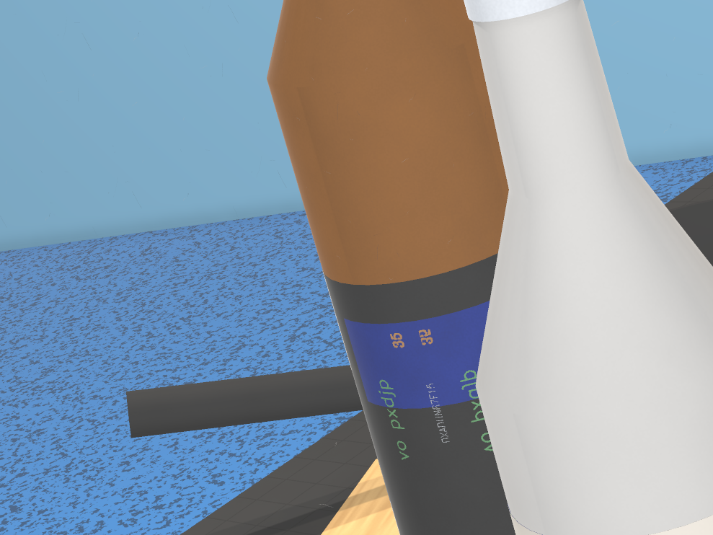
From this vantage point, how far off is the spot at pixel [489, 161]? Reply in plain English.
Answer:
I'd say 29.9 inches.
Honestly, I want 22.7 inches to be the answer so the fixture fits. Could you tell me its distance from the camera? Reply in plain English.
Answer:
I'd say 29.9 inches.
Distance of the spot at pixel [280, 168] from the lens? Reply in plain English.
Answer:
Its depth is about 149.8 inches.
